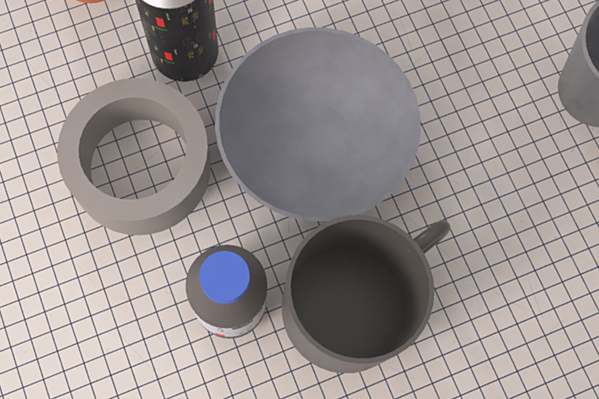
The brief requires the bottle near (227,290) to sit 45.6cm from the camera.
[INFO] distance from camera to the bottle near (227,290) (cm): 52.2
